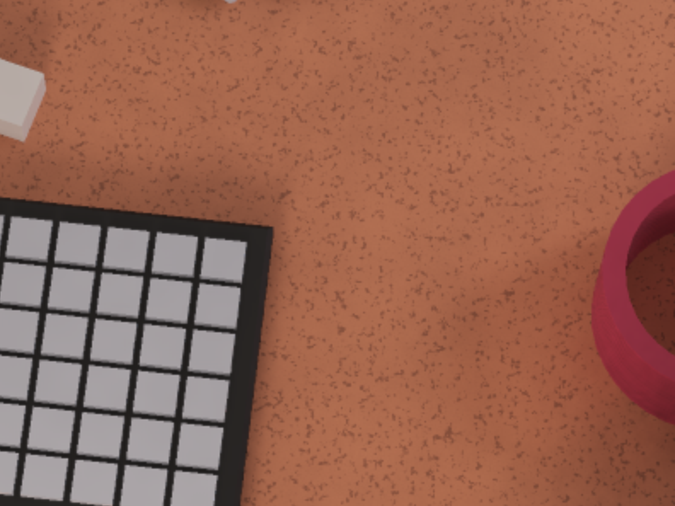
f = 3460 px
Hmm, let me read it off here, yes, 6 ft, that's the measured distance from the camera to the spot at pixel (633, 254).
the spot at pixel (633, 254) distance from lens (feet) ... 6
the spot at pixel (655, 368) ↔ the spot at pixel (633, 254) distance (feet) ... 0.3
